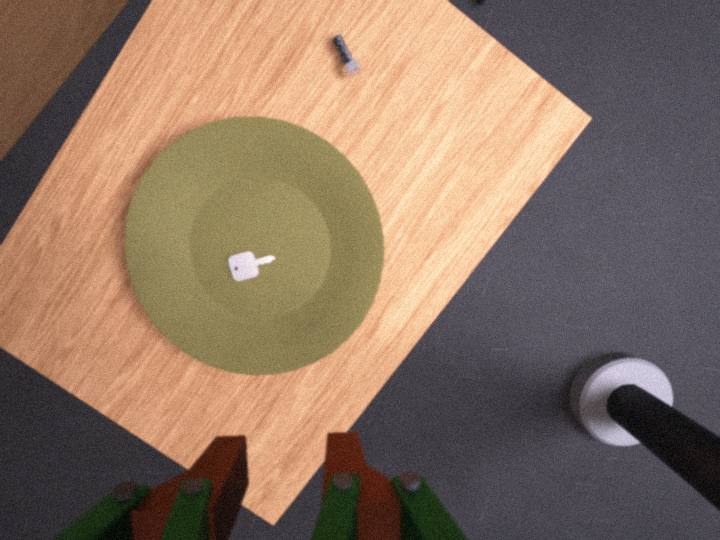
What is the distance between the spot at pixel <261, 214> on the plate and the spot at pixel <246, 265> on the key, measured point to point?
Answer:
0.05 m.
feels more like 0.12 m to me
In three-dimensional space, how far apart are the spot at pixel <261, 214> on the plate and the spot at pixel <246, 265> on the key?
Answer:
0.05 m.
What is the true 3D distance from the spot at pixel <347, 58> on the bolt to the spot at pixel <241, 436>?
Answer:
0.333 m.
